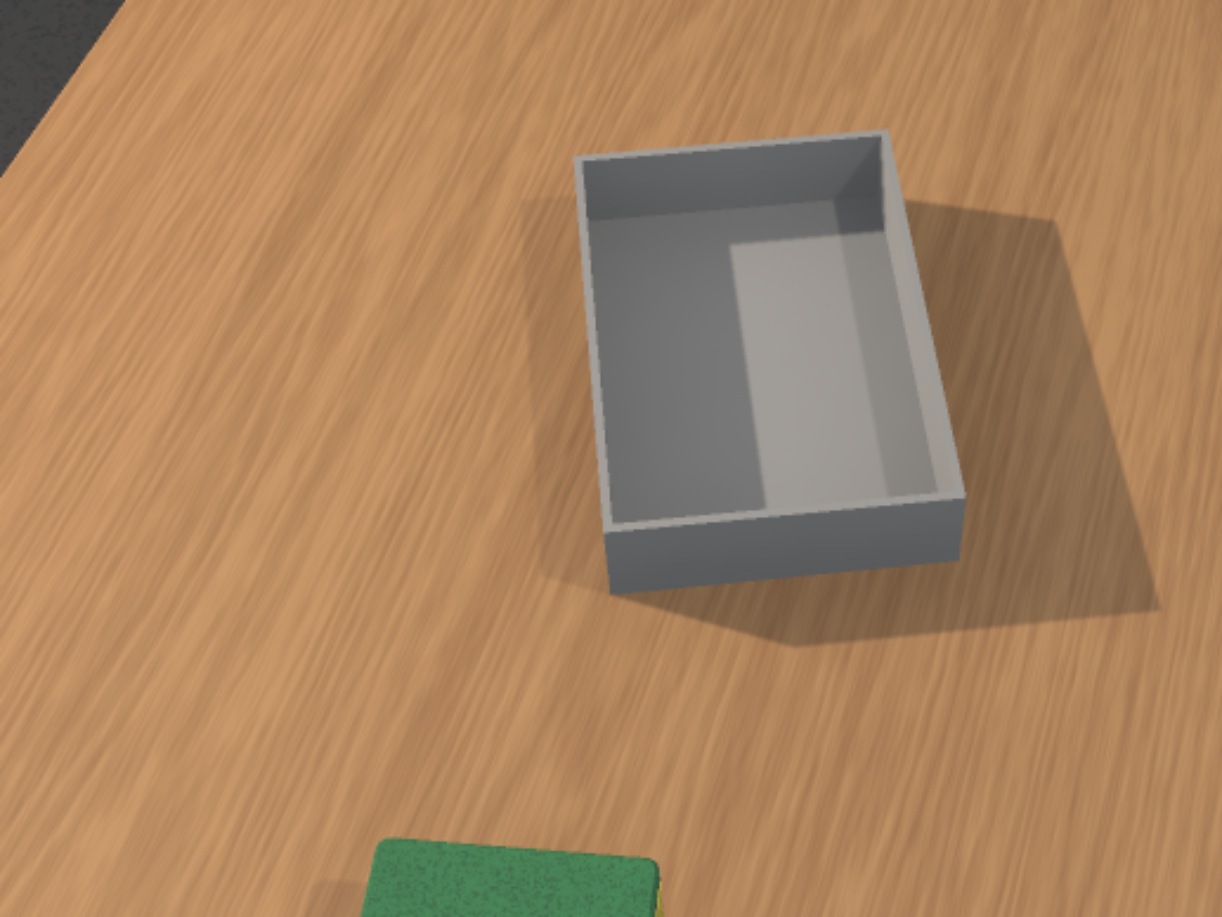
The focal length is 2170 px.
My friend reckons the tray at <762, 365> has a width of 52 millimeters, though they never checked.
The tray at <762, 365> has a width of 99 millimeters.
